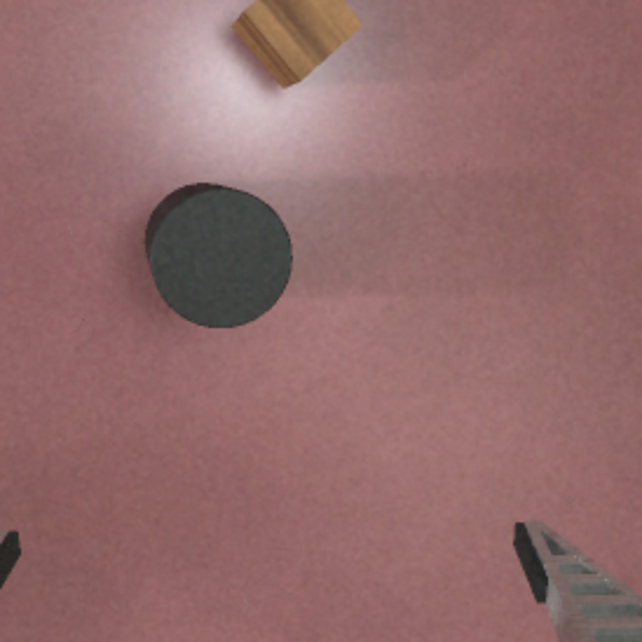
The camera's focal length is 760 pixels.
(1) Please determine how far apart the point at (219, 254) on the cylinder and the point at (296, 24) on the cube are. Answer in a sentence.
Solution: The vector from the point at (219, 254) on the cylinder to the point at (296, 24) on the cube has a length of 3 in.
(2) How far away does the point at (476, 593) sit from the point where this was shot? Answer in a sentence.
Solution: Seen from the camera, the point at (476, 593) lies at a depth of 12.7 in.
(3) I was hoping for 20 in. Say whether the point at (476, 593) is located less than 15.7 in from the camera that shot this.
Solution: Yes.
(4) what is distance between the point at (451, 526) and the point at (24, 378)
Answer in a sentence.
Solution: In the real scene, the point at (451, 526) and the point at (24, 378) are separated by 6.9 in, point to point.
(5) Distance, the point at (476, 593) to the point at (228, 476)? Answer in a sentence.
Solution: A string stretched from the point at (476, 593) to the point at (228, 476) would measure 4.8 in.
